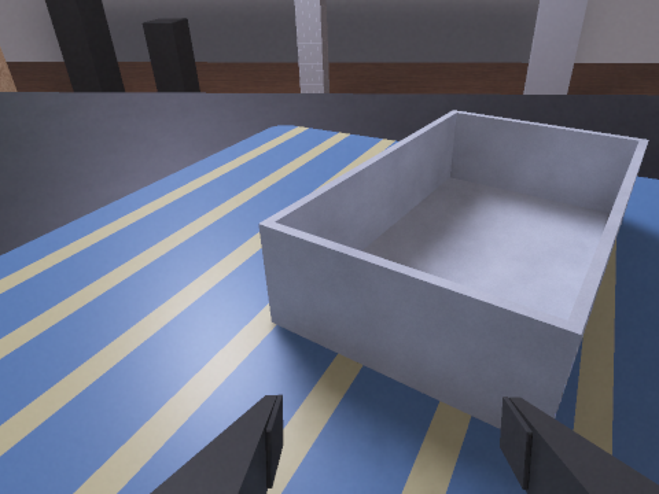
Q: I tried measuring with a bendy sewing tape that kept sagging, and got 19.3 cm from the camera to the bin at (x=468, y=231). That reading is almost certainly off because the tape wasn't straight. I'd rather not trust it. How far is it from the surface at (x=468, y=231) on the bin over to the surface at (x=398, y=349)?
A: 12.4 cm
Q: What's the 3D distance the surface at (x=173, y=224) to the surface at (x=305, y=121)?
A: 22.9 cm
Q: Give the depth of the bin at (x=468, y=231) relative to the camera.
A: 27.1 cm
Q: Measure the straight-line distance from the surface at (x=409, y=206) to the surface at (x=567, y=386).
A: 14.9 cm
